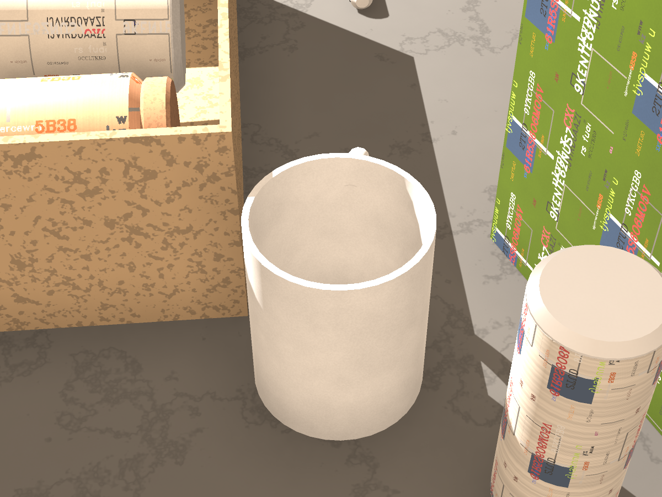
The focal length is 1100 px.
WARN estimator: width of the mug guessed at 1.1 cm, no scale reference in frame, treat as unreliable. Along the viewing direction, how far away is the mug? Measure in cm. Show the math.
Actual size: about 7.7 cm
Edges: (248, 302), (430, 286)
Size in the image = sqrt((430 - 248)^2 + (302 - 286)^2) = 183 px
Depth = focal length * actual size / size in the image = 1100 * 7.7 / 183 = 46.3 cm
